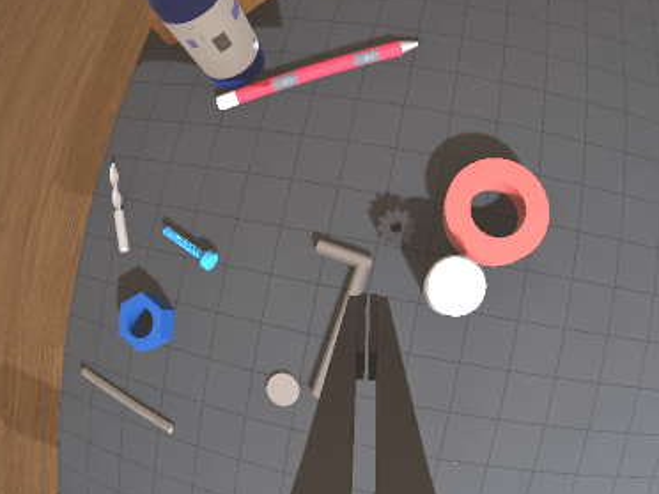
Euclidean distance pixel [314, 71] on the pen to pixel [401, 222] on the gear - 11.3 centimetres.
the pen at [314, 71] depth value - 27.1 centimetres.
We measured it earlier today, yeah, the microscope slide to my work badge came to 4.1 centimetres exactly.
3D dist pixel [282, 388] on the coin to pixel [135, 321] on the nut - 10.6 centimetres.
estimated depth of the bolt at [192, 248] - 26.9 centimetres.
